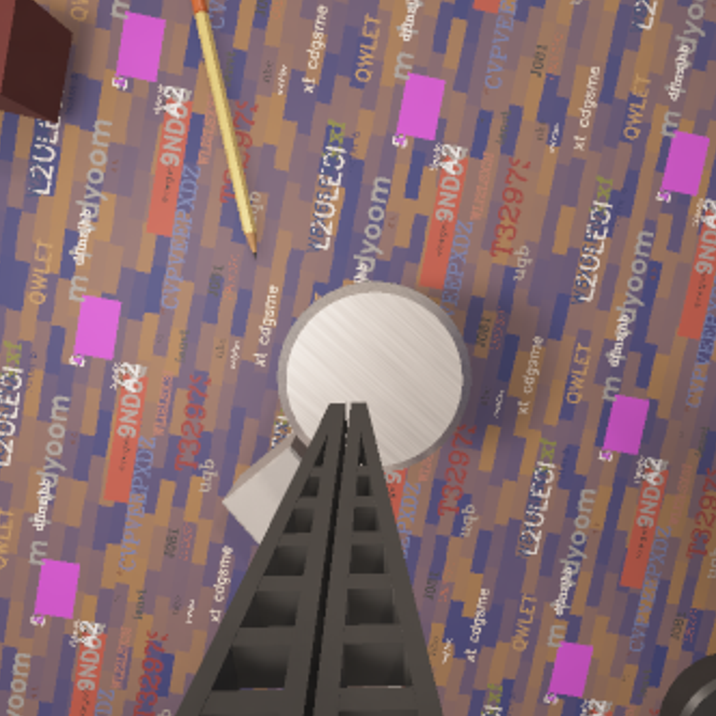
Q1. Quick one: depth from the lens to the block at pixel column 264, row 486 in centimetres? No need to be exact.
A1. 29

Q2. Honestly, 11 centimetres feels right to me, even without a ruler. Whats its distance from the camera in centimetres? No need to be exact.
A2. 29

